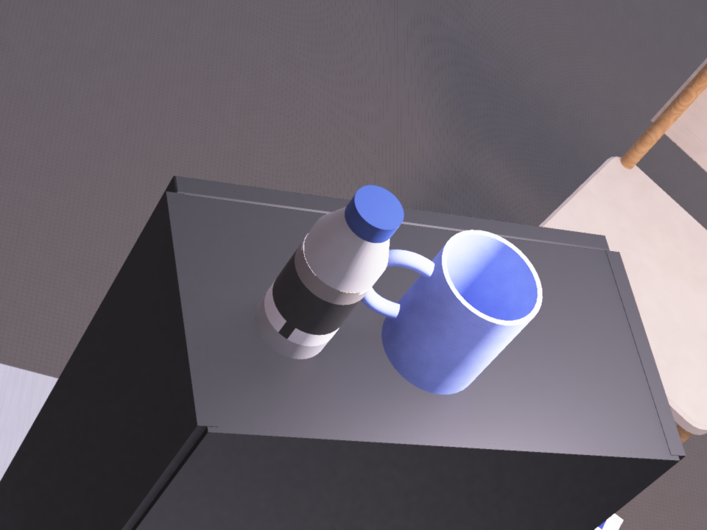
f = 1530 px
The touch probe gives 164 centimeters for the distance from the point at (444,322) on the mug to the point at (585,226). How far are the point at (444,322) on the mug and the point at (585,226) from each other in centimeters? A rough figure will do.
Using the given value, 164 centimeters.
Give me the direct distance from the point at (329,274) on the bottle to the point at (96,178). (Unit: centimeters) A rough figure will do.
188 centimeters
